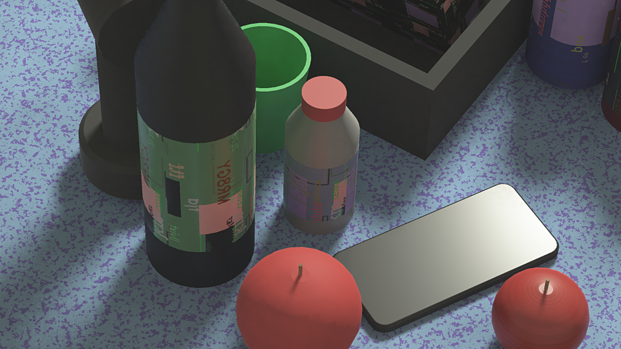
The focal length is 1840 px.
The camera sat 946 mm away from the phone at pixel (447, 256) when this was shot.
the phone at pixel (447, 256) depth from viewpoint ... 946 mm
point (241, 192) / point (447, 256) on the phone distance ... 121 mm
